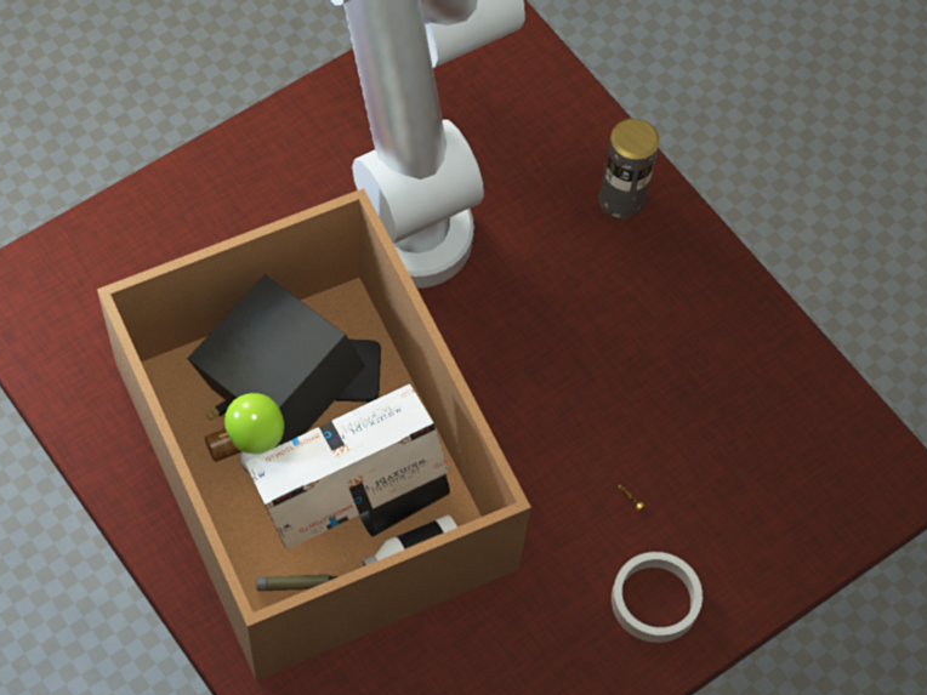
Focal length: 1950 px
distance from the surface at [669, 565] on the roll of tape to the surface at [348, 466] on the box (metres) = 0.4
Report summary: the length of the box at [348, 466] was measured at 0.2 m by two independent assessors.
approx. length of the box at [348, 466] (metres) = 0.2
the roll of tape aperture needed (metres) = 0.1
